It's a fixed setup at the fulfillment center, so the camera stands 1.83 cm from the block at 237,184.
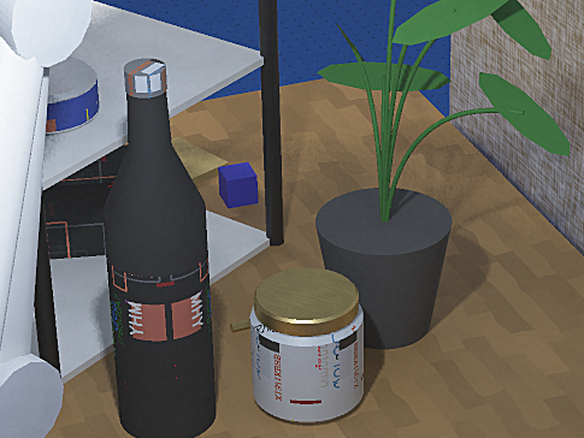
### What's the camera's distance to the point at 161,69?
Approx. 1.4 metres.

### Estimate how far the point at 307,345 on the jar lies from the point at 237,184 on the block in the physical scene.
Approx. 0.36 metres.

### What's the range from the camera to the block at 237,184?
That 1.83 cm doesn't fit this picture. I'd estimate 1.83 metres.

